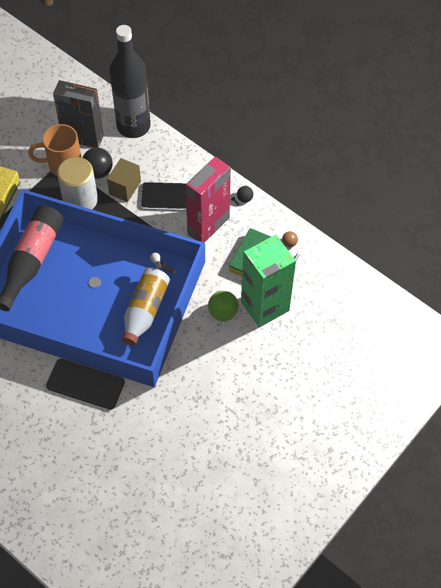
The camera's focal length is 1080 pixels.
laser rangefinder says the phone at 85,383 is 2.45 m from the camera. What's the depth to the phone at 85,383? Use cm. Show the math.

Distance from the camera ≈ 245.0 cm (from the question)
So the depth is 245.0 cm.
